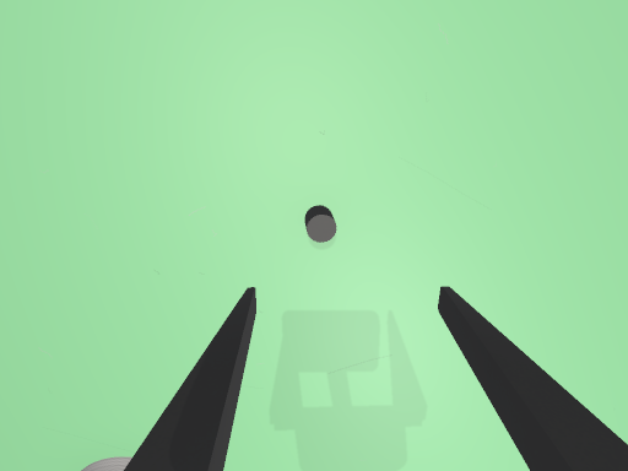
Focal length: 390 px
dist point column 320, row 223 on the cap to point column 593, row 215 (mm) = 206
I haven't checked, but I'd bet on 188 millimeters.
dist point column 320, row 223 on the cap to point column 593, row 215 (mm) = 206
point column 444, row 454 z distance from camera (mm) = 371
